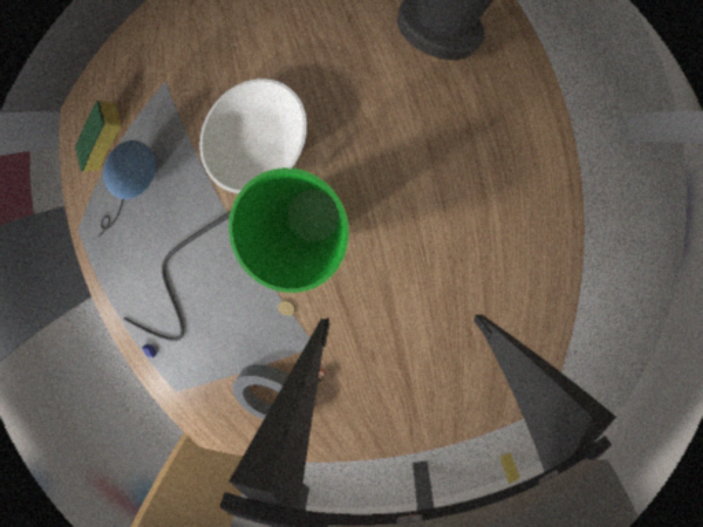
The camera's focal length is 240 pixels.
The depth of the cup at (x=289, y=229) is 21.7 cm.
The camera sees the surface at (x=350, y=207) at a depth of 21.7 cm.
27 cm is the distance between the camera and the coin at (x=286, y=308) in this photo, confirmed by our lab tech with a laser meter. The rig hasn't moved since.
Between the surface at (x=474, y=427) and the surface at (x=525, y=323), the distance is 25 cm.
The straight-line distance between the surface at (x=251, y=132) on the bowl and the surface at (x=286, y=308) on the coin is 20.1 cm.
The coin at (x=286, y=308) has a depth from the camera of 27 cm.
